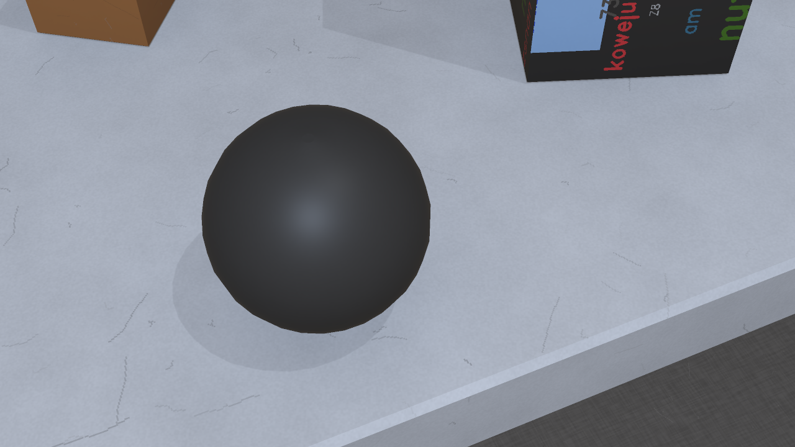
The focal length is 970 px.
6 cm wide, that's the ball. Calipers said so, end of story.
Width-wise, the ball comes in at 6 cm.
